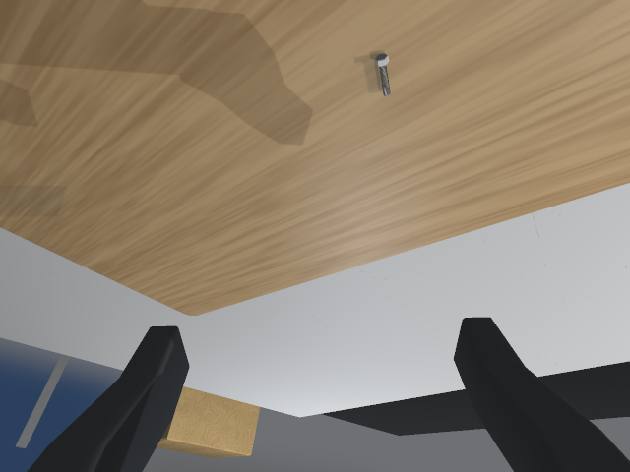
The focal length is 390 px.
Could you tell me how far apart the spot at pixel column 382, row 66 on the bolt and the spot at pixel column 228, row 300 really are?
26 centimeters
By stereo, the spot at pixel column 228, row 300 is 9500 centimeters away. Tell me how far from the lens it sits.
I think there's been a mix-up: it looks like 35.6 centimeters, not 9500 centimeters.
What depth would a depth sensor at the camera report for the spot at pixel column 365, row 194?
21.9 centimeters
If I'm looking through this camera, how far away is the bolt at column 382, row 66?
15.3 centimeters
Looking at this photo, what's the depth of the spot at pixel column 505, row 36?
14.2 centimeters
